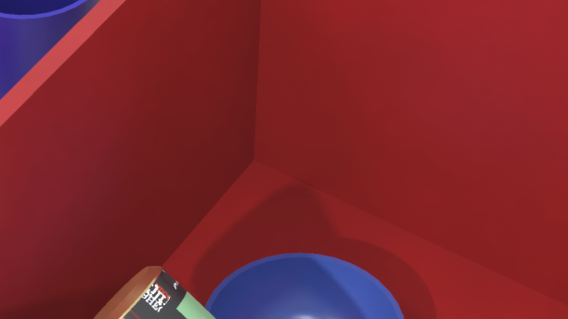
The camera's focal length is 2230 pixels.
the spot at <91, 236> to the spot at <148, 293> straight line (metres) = 0.111
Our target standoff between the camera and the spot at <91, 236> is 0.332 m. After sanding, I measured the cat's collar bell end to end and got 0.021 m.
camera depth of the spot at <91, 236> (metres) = 1.105
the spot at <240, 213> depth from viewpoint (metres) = 1.235
